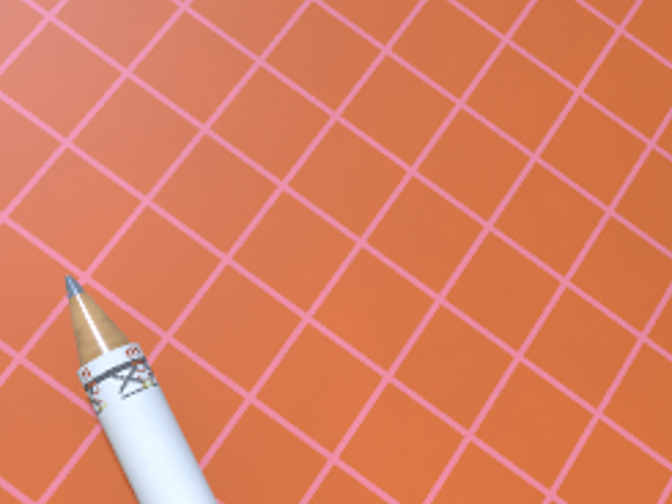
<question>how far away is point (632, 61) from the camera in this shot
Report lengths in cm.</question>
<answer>22 cm</answer>
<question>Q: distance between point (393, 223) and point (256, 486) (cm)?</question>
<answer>7 cm</answer>
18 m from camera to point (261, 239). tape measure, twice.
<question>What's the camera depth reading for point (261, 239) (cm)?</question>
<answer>I think there's been a mix-up: it looks like 18 cm, not 18 m.</answer>
